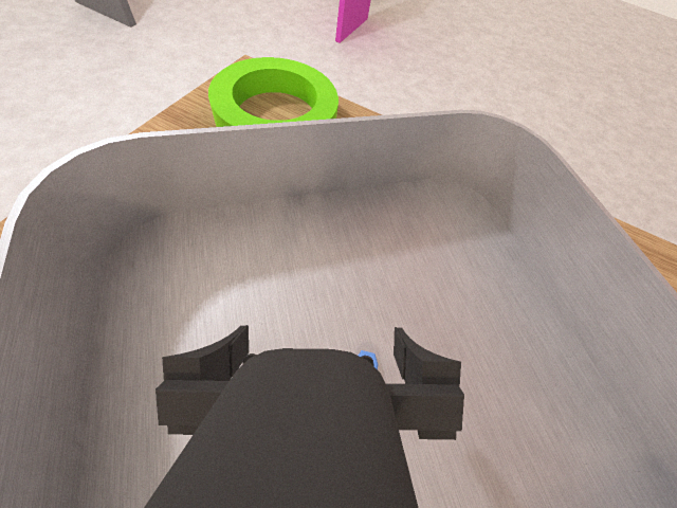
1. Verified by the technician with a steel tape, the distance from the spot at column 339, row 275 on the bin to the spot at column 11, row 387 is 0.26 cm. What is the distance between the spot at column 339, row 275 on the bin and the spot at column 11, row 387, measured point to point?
About 16.5 cm, going by the photo. Is 0.26 cm a typo?
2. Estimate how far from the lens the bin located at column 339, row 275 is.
21.5 cm or so.
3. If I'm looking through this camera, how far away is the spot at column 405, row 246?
23.4 cm, roughly.
